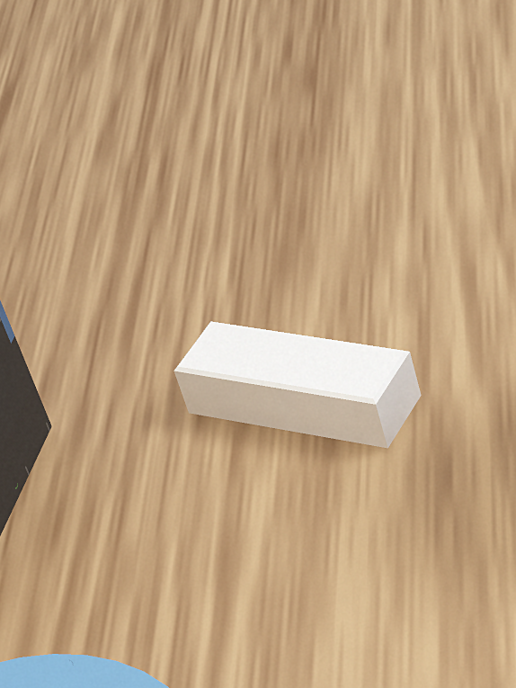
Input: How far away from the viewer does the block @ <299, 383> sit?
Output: 63.8 cm
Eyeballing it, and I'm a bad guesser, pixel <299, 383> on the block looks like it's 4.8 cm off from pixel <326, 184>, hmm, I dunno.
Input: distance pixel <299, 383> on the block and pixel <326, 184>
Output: 13.2 cm
